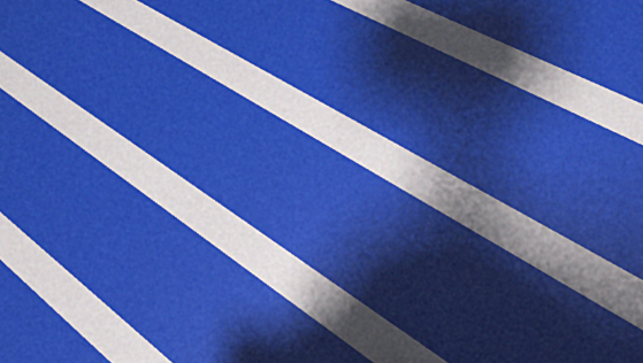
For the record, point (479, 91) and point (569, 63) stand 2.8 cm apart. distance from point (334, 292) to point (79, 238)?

around 8.9 cm

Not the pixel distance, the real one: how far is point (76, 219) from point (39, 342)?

around 3.9 cm

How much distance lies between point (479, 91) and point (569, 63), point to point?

2.8 cm

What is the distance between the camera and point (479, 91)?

around 15.3 cm

